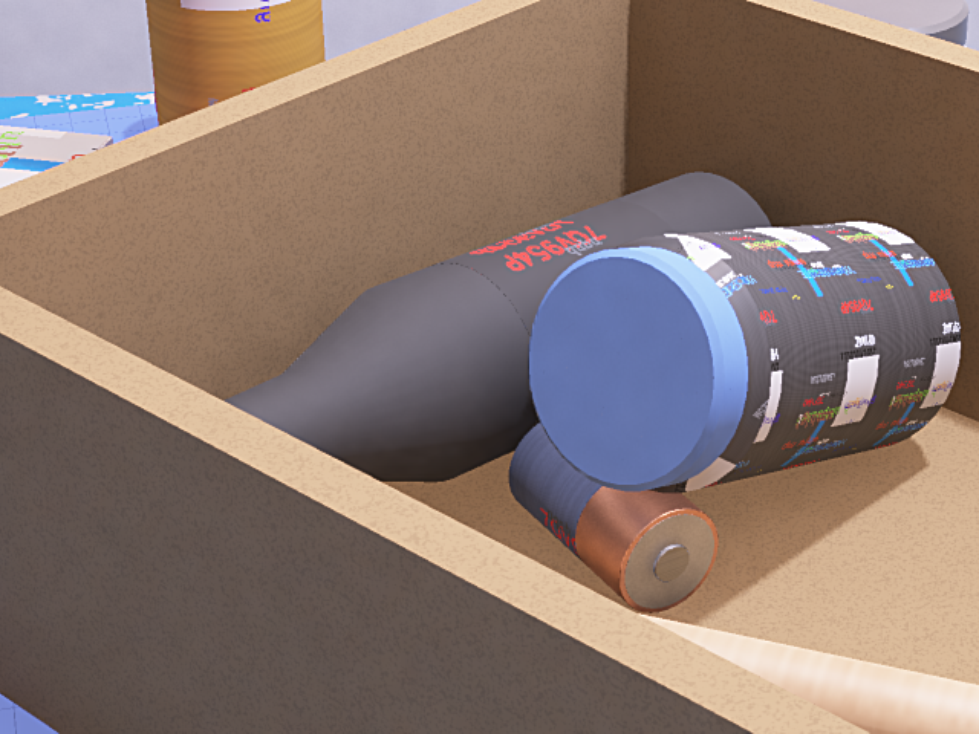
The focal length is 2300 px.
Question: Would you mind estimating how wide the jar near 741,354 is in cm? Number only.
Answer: 7

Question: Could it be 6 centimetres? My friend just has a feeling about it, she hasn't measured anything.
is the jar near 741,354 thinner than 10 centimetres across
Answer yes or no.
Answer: yes

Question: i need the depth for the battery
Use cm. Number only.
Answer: 63

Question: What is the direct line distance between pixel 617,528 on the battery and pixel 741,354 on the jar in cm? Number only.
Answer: 7

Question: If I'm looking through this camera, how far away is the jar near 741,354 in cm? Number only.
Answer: 60

